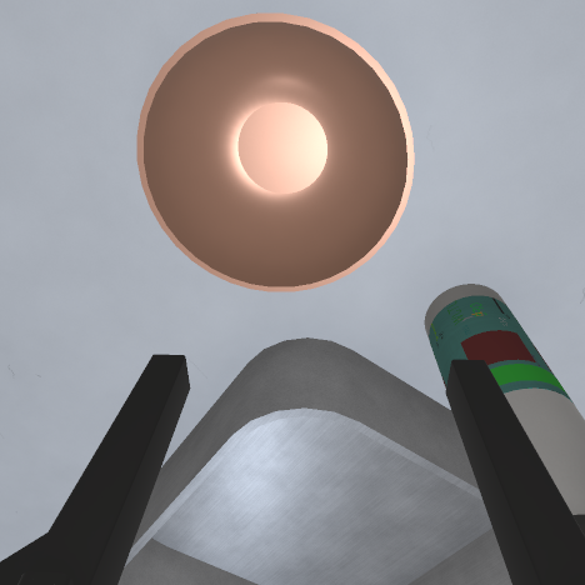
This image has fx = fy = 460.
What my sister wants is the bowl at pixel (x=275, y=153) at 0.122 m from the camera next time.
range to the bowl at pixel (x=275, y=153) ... 0.253 m.
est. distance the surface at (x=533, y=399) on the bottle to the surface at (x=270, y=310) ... 0.165 m.
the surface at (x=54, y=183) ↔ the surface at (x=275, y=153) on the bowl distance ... 0.131 m.
